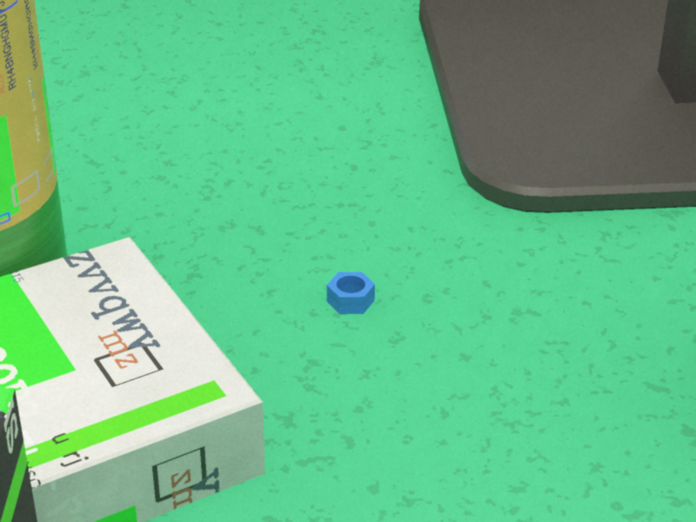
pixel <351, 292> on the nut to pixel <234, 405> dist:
9.2 cm
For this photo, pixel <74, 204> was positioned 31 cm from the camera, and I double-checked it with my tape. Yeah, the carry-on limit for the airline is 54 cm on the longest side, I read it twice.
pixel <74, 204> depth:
31 cm
